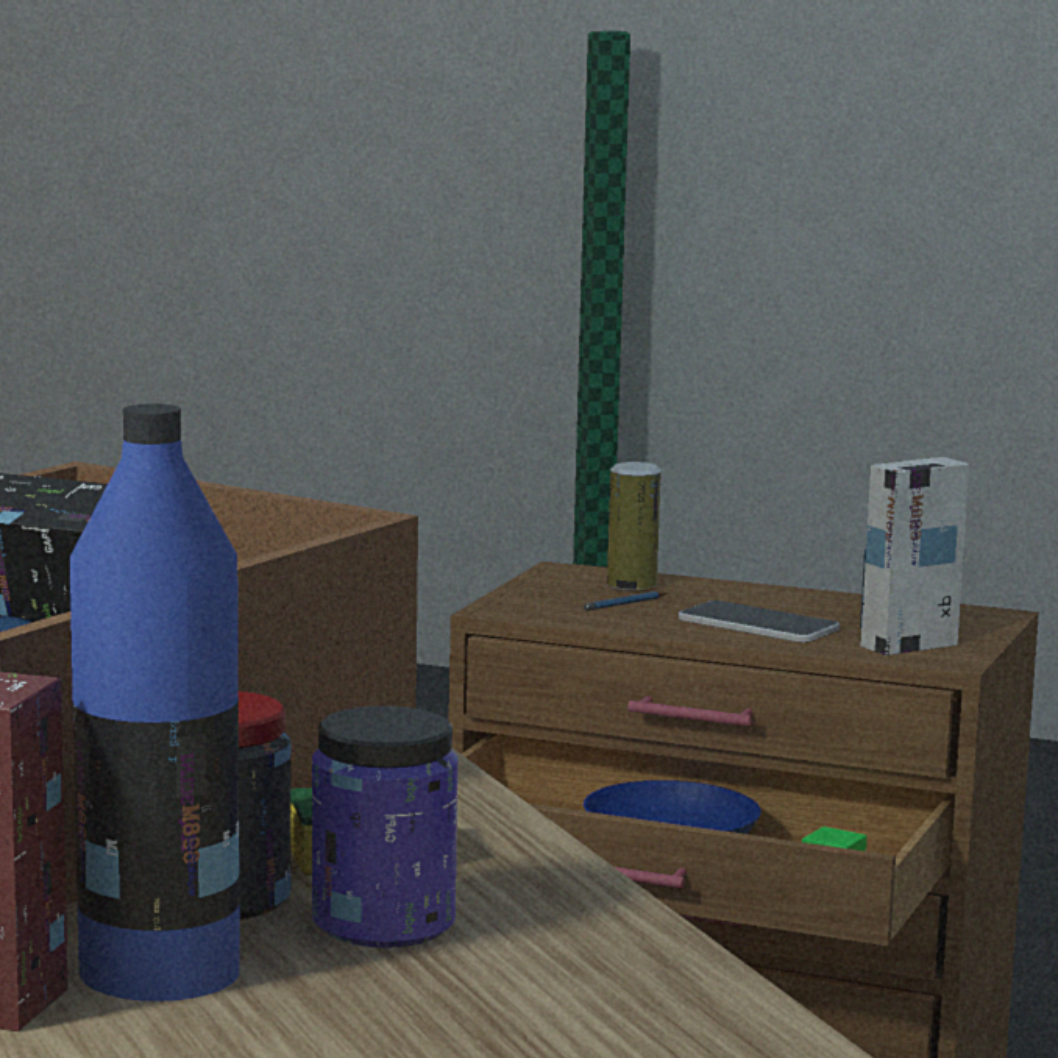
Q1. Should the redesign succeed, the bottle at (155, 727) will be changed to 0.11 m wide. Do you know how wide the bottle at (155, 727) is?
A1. 0.09 m.

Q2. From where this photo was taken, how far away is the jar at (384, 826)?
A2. 1.6 m.

